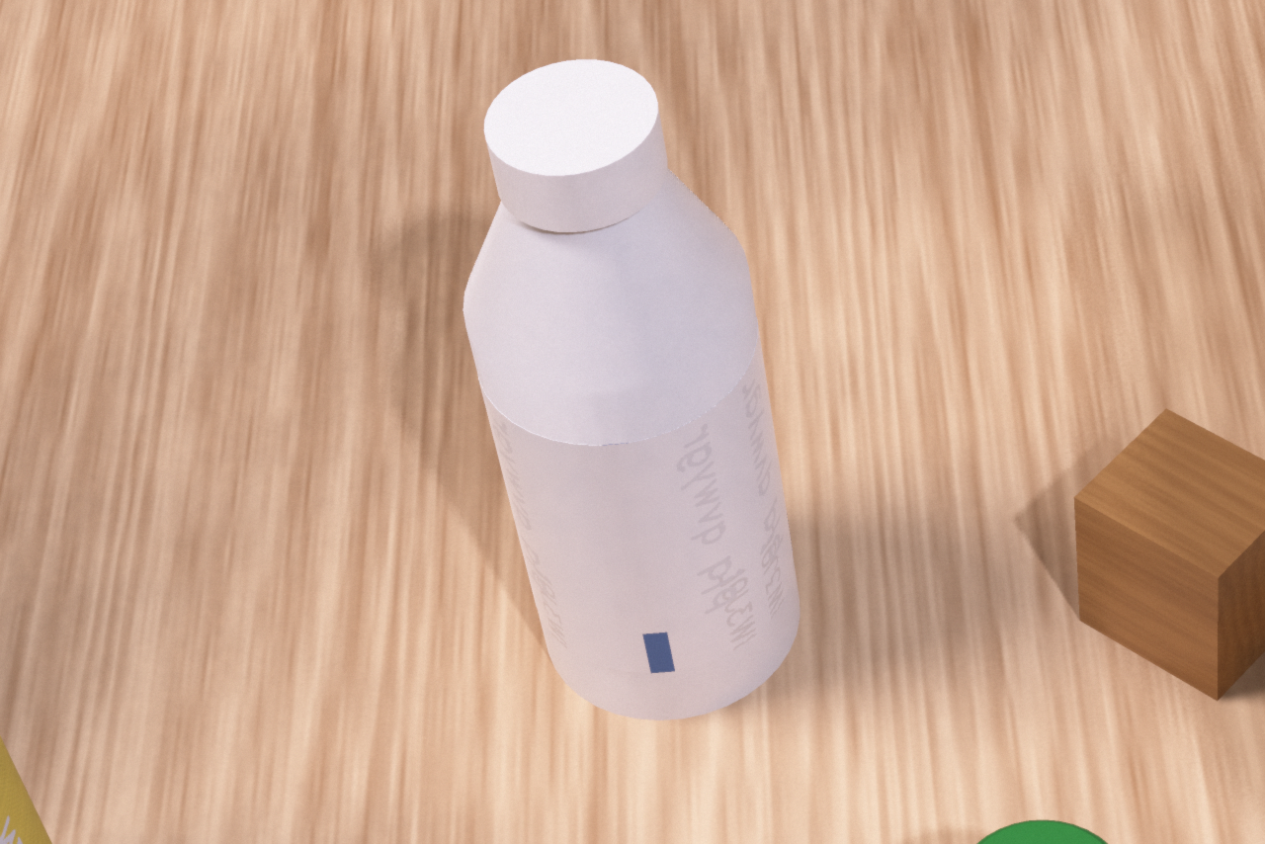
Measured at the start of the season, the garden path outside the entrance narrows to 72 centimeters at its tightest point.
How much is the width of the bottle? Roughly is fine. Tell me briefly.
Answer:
5 centimeters wide.
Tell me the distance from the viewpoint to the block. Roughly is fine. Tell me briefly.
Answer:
54 centimeters.
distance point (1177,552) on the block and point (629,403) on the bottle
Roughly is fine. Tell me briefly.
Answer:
roughly 11 centimeters
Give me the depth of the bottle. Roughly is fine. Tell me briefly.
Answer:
About 52 centimeters from the camera.
